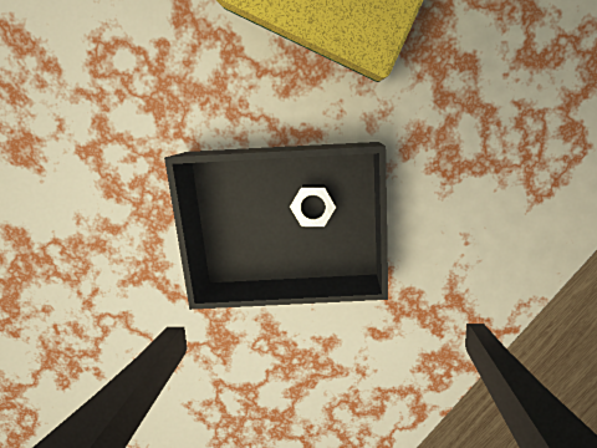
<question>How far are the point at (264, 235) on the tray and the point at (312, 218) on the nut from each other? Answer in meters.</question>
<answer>0.039</answer>
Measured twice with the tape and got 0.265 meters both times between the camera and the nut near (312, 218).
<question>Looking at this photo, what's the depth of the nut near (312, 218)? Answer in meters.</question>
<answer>0.265</answer>
